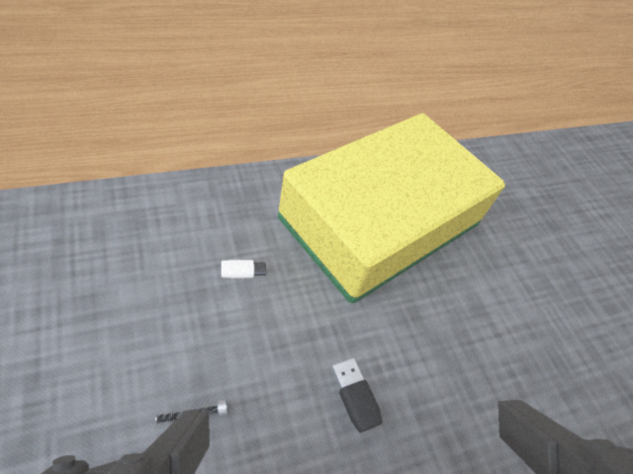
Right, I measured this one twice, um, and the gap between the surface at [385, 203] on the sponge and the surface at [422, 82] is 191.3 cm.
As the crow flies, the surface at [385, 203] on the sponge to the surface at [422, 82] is 191.3 cm.
